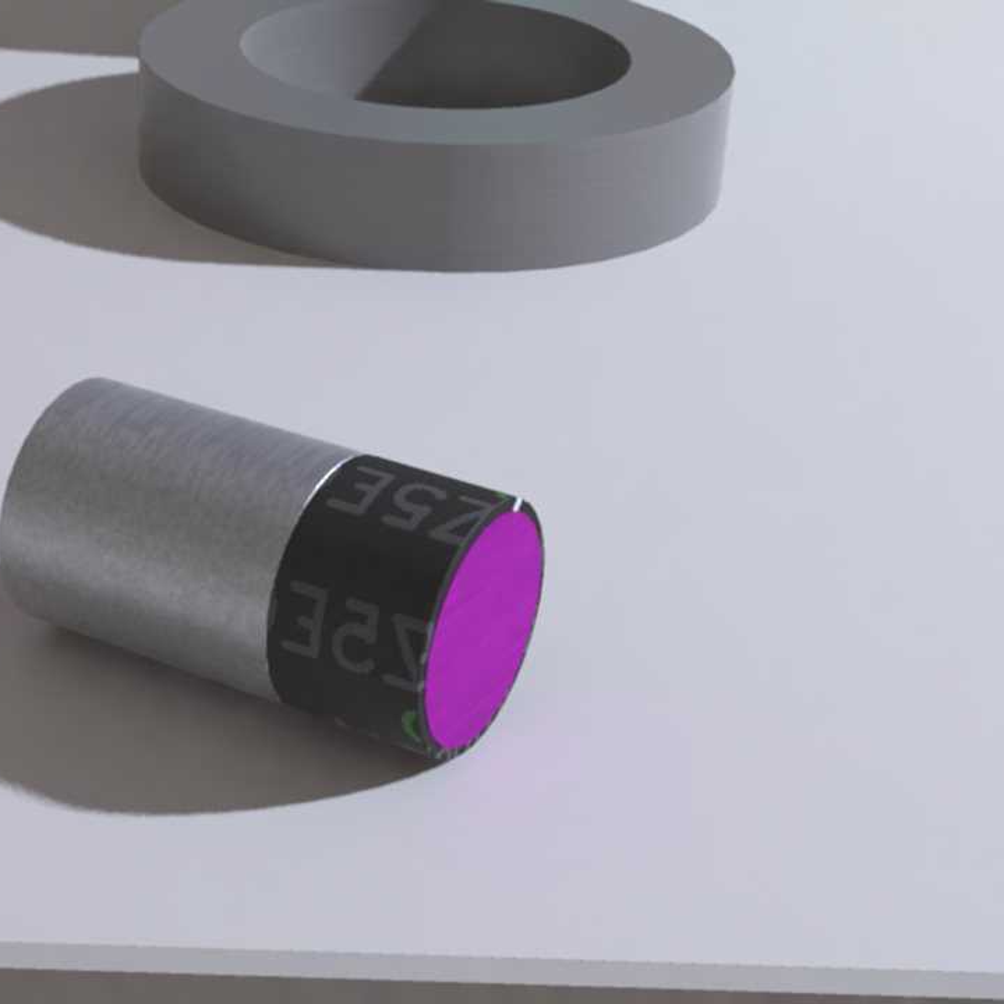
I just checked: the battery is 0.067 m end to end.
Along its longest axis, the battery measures 0.067 m.
